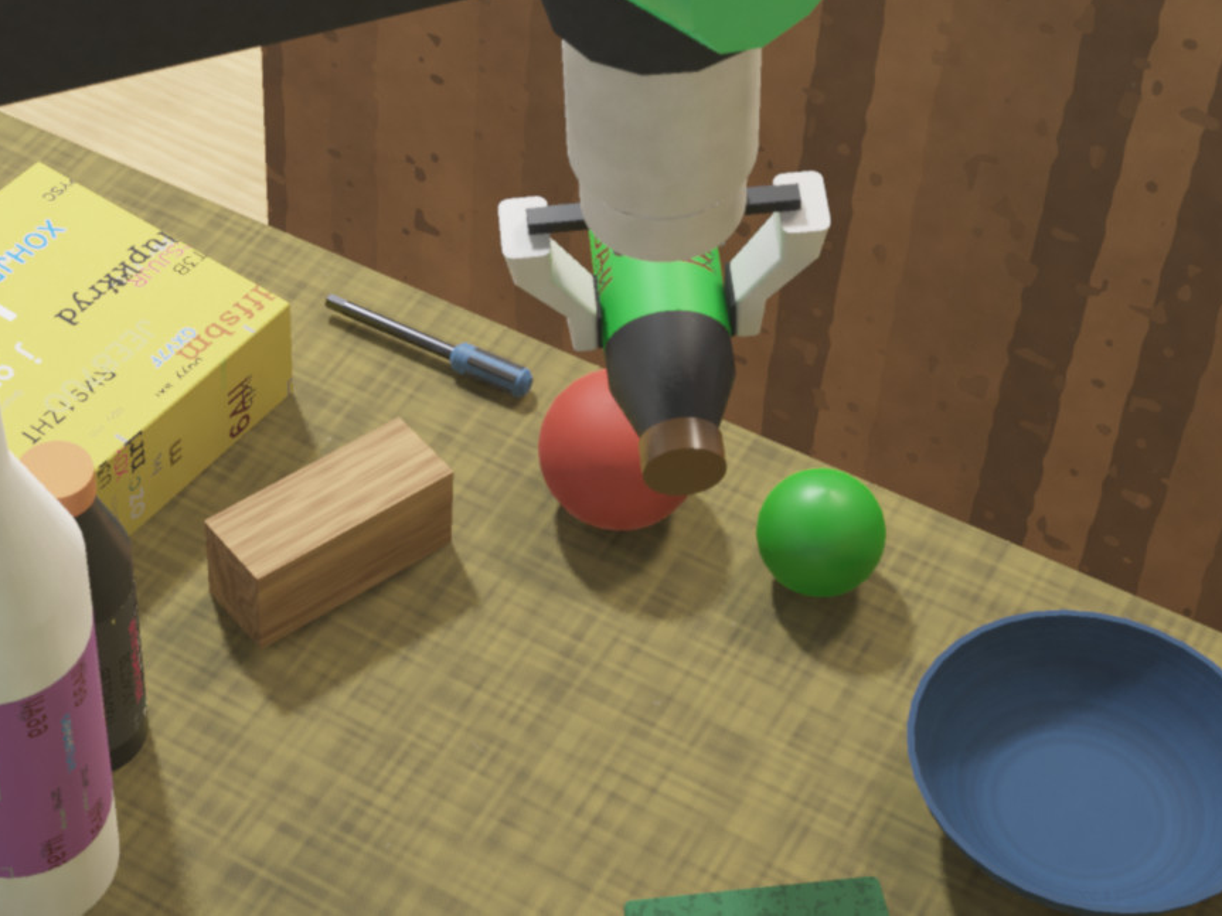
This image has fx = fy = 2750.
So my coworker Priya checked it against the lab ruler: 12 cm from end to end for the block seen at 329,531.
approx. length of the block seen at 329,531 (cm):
12
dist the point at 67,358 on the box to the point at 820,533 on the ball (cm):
35
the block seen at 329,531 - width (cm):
6
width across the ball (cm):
6
